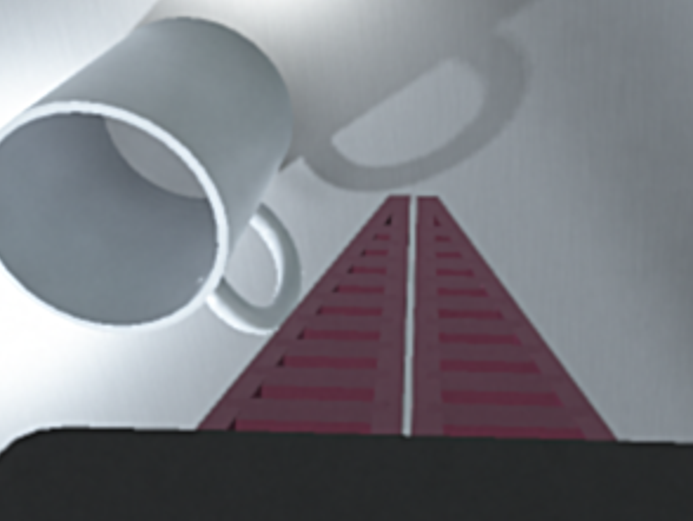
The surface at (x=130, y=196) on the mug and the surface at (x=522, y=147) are 17 centimeters apart.
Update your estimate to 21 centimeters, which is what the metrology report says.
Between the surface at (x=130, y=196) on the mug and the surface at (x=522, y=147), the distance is 21 centimeters.
